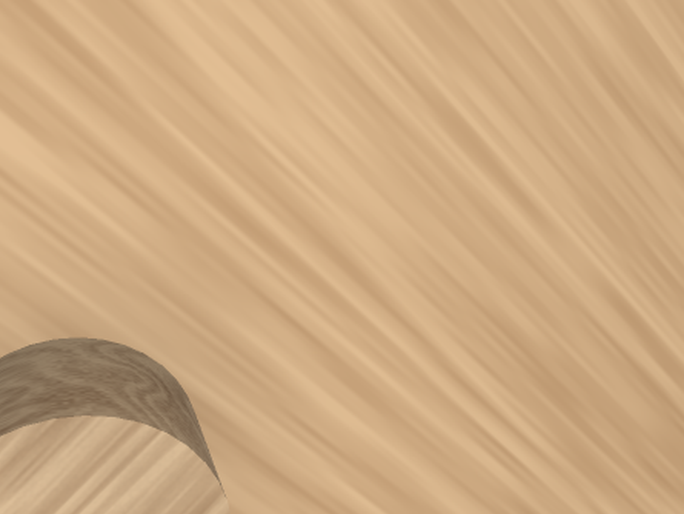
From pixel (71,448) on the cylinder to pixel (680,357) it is 0.162 m.
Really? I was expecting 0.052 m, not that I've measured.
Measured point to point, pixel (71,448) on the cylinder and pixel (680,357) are 0.162 m apart.
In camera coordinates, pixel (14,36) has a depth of 0.159 m.
